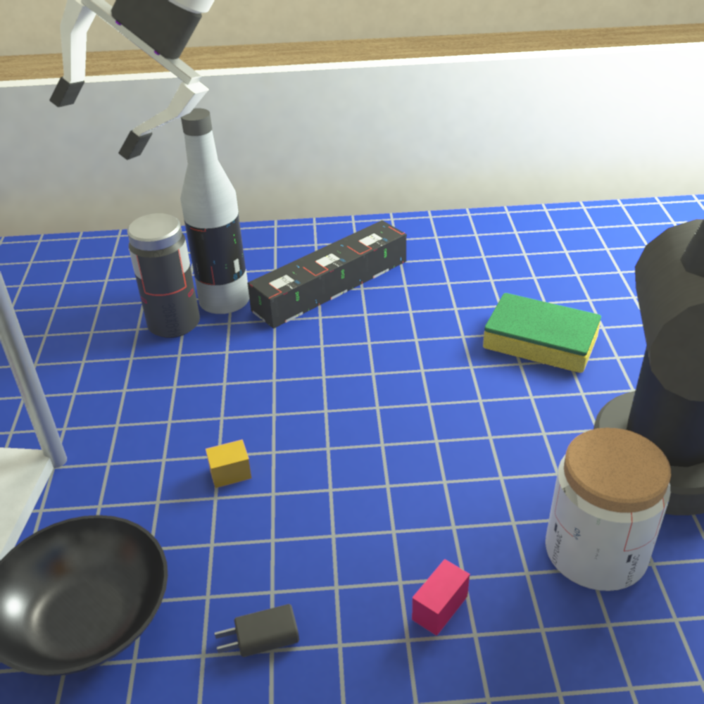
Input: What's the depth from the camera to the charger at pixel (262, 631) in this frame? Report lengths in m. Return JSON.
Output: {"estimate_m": 0.636}
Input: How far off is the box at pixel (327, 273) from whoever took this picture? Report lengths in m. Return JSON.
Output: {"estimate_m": 0.964}
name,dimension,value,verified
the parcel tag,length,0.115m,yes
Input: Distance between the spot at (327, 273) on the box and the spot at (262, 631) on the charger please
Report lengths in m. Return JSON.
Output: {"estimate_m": 0.447}
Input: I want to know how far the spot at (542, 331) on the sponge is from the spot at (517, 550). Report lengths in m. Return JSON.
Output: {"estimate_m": 0.267}
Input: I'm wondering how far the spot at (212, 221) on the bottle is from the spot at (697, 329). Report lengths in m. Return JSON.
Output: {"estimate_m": 0.508}
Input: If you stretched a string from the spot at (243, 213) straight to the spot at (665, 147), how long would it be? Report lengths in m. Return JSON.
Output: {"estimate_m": 0.603}
